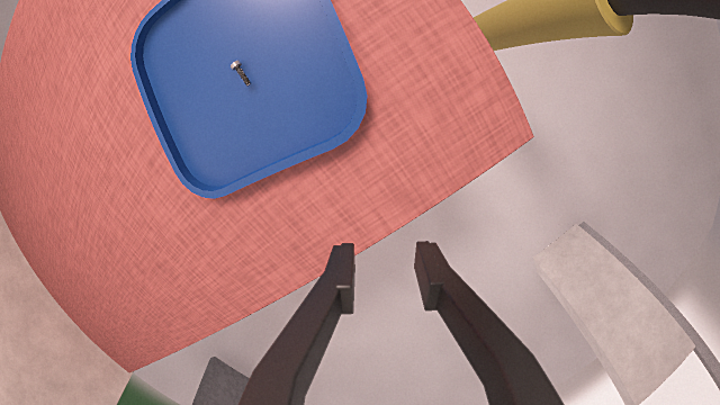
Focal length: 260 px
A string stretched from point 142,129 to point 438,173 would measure 0.311 metres.
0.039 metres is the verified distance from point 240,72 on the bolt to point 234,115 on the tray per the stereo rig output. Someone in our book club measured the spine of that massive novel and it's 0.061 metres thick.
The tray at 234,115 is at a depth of 0.202 metres.
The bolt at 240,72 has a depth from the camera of 0.18 metres.
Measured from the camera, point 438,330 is 1.427 metres away.
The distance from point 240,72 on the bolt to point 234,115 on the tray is 0.039 metres.
